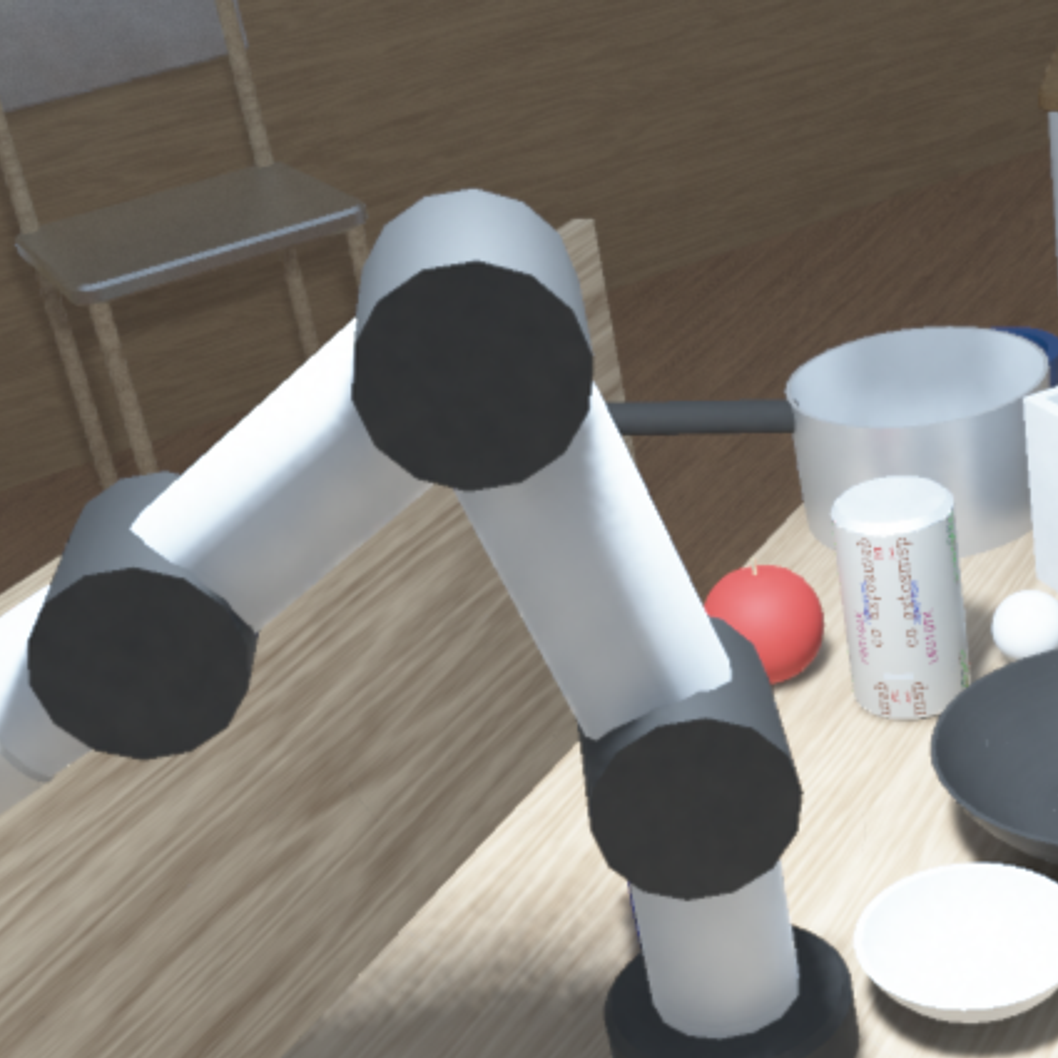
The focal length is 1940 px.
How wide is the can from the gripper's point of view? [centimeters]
That'd be about 6.5 cm.
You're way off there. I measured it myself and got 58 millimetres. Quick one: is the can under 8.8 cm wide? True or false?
True
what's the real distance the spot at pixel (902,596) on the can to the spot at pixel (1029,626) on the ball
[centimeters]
8 cm
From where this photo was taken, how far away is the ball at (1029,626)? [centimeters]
95.2 cm from the camera.
